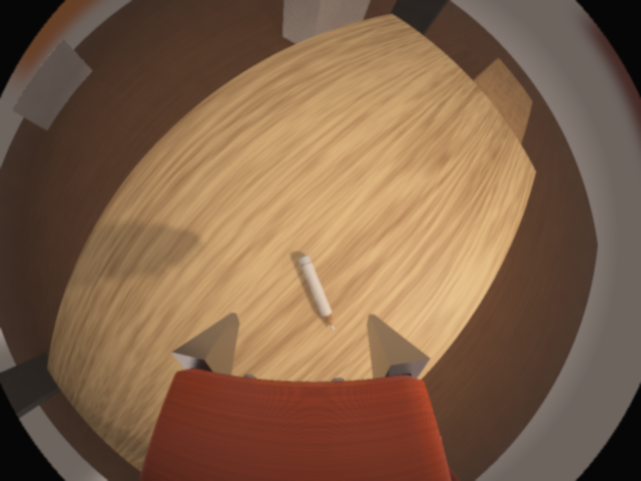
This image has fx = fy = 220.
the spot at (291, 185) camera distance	24.2 centimeters
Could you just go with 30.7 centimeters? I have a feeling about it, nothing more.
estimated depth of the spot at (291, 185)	24.2 centimeters
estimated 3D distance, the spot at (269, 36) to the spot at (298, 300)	174.2 centimeters
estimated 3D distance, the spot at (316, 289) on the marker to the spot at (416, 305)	13.6 centimeters
